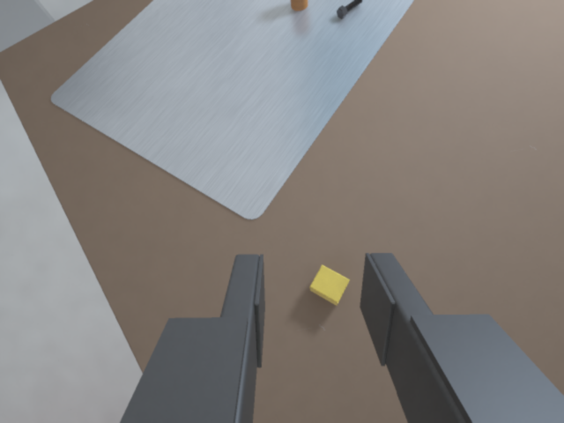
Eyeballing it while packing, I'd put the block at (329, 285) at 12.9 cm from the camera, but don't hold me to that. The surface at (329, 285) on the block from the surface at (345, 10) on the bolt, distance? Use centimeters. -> I'd say 35.3 cm.
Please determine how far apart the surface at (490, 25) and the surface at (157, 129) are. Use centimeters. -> They're about 42.2 cm apart.
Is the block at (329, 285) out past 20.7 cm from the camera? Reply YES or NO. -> YES
